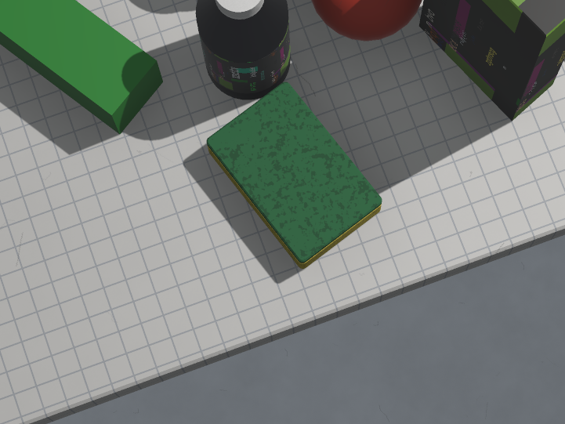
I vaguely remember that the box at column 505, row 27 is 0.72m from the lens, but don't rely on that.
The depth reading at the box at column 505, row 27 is 0.99m.
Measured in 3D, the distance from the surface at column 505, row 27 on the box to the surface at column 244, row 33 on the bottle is 0.157m.
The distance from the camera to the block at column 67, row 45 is 1.085m.
